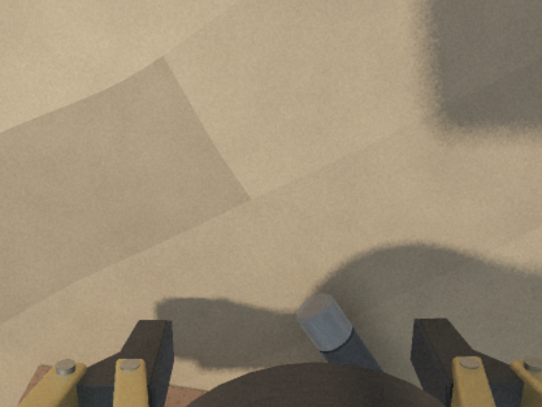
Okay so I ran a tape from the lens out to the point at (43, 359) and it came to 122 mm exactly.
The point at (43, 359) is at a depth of 122 mm.
